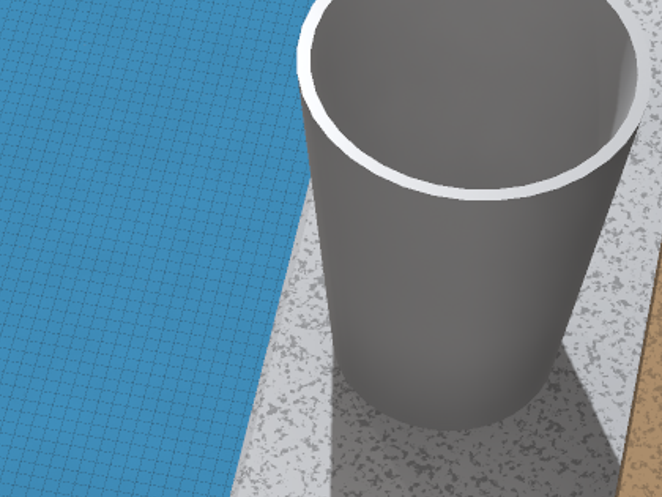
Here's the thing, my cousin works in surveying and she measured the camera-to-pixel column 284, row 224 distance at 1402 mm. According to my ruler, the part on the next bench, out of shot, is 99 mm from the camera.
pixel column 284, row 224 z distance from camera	1402 mm.
